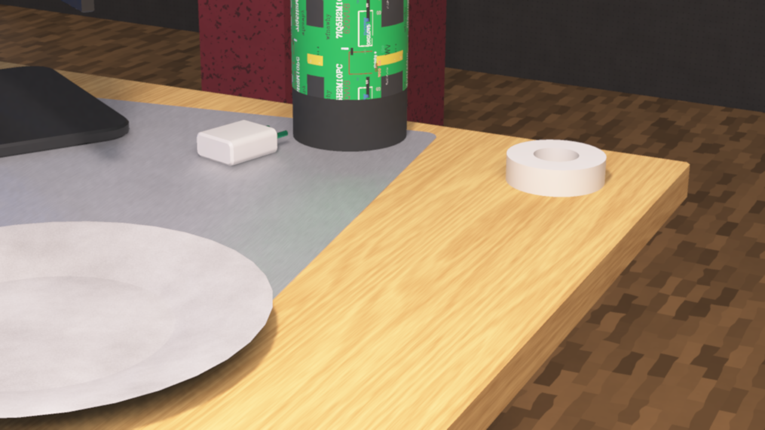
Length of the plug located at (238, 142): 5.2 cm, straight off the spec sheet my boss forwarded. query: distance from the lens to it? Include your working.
True size ~ 5.2 cm (your figure)
Edges: (198, 153), (276, 131)
Size in the image = sqrt((276 - 198)**2 + (153 - 131)**2) = 81 px
Focal length ~ 1390 px
Depth = focal length * true size / size in the image = 1390 * 5.2 / 81 = 89.2 cm
